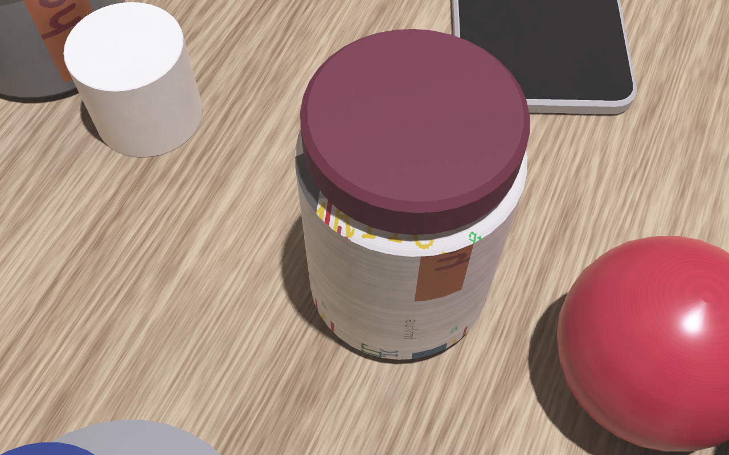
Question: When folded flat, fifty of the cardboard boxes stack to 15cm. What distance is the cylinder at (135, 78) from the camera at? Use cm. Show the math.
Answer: Real span: about 4.3 cm
Edge pixels: (84, 103), (188, 54)
Span in the image = sqrt((188 - 84)^2 + (103 - 54)^2) = 115 px
Focal length: about 790 px
Depth = focal length * real span / span in the image = 790 * 4.3 / 115 = 29.5 cm
